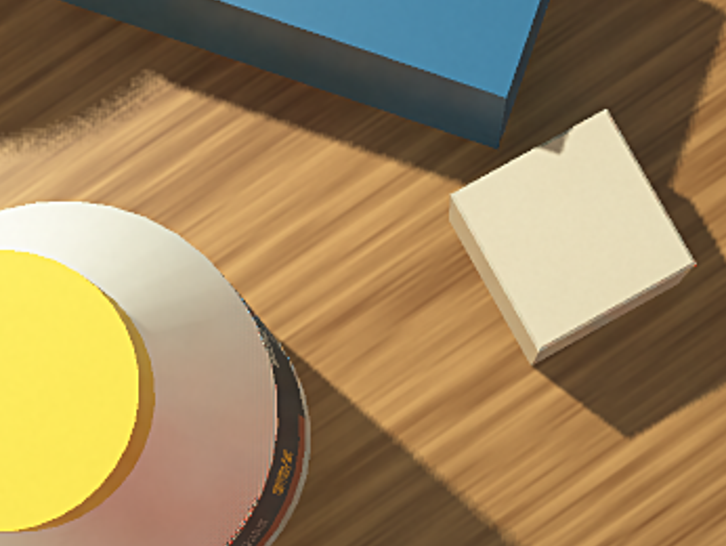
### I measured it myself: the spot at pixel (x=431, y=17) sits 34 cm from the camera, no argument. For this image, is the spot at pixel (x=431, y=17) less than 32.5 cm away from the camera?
No

